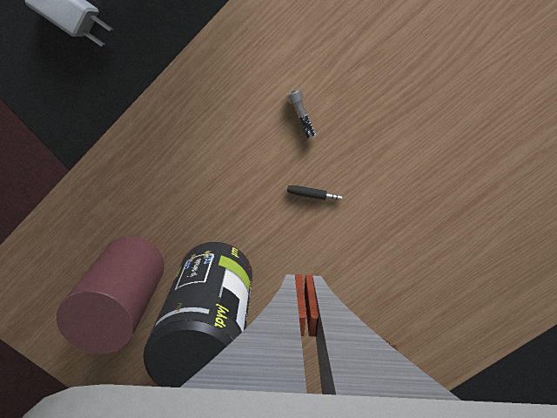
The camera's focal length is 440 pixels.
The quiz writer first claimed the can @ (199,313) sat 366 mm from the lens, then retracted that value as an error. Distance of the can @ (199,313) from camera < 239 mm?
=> No.
